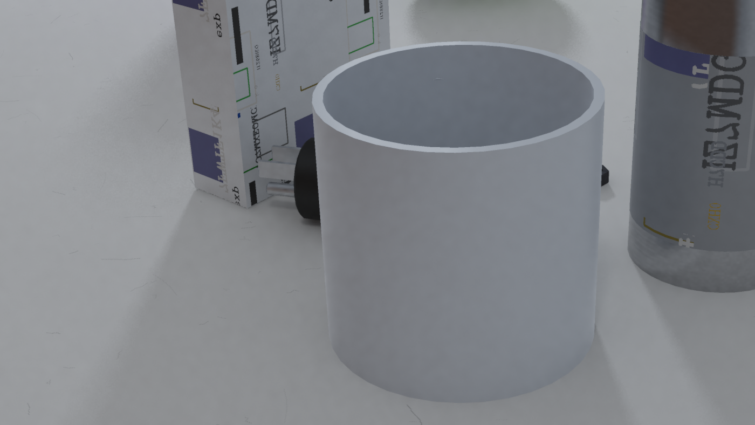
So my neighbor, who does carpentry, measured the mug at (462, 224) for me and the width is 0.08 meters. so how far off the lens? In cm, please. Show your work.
Real span = 8.0 cm (given)
Endpoints: (321, 222), (598, 222)
Apparent span = 598 - 321 = 277 px
Focal length ≈ 1230 px
Distance = focal length · real span / apparent span = 1230 · 8.0 / 277 = 35.5 cm
